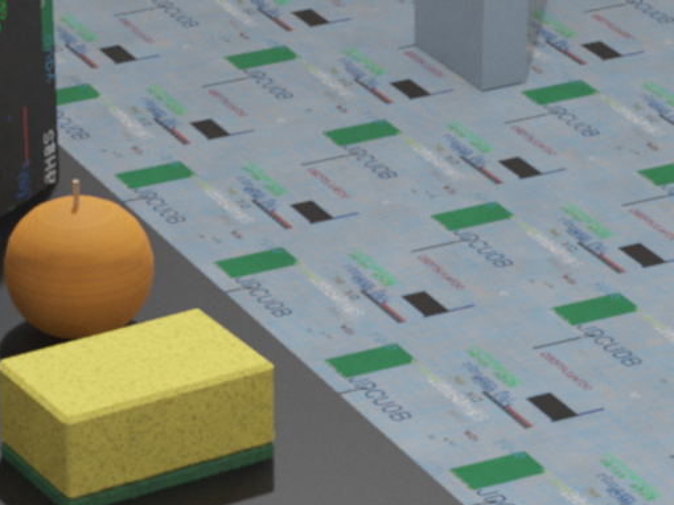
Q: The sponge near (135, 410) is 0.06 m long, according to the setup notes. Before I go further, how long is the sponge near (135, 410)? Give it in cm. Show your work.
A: Physical size ≈ 6.0 cm (from the question)
Answer: 6.0 cm
